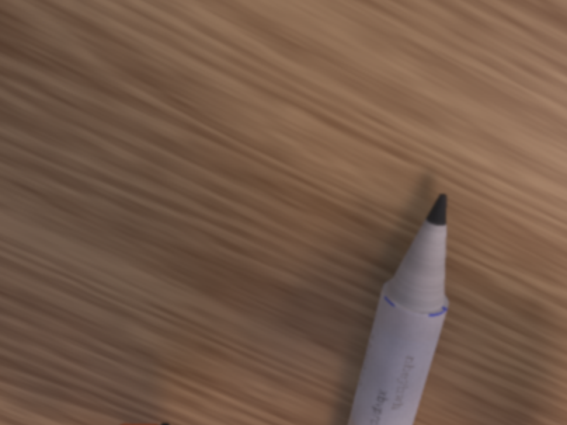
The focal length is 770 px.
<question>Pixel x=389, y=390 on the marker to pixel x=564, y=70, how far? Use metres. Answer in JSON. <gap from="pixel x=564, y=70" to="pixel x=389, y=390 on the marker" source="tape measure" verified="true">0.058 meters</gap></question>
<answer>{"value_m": 0.058}</answer>
